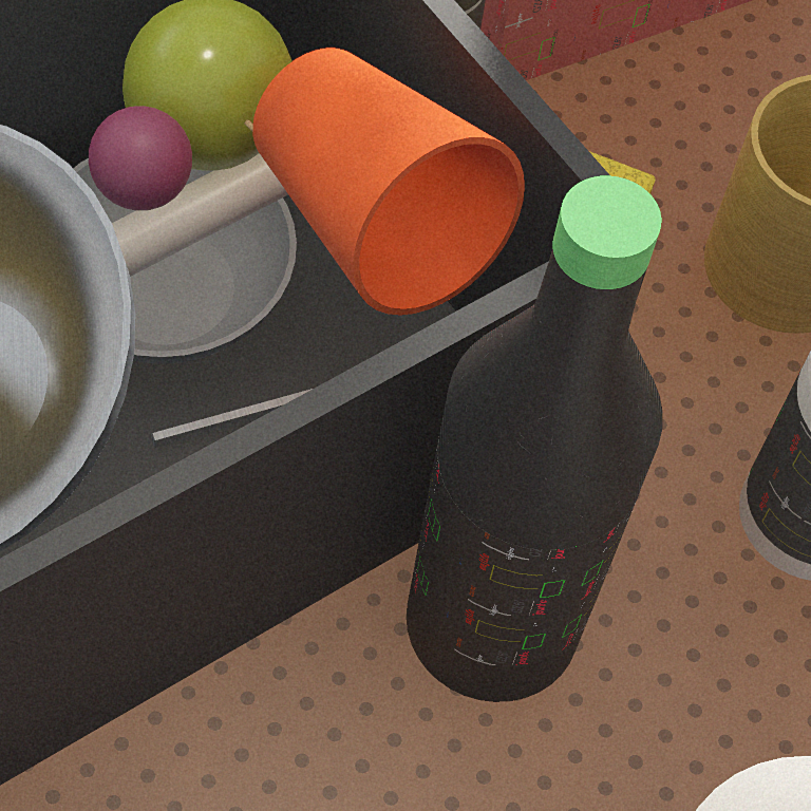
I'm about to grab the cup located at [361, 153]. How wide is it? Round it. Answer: 7 cm
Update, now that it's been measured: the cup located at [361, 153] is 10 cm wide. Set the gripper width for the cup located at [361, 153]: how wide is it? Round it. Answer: 10 cm
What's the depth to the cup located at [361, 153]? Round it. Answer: 100 cm
